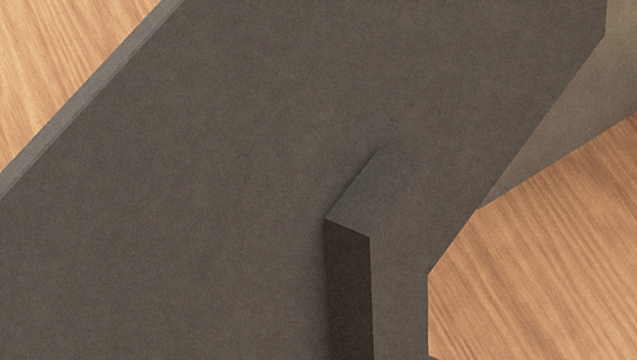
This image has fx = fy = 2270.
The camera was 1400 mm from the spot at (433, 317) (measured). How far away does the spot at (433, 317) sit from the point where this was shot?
1400 mm.
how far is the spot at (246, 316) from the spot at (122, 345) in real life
114 mm.
